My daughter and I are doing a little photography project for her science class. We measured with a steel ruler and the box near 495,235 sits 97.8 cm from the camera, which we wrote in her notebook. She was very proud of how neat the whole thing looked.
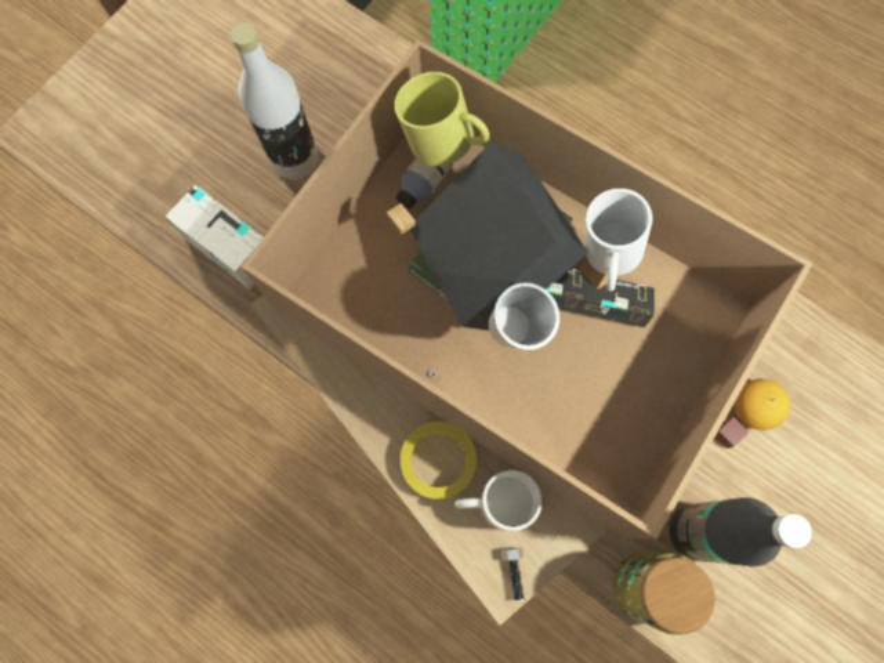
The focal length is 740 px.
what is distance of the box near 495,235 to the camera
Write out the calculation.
Distance from the camera: about 97.8 cm (as stated)
No estimate is needed, so the answer is 97.8 cm.
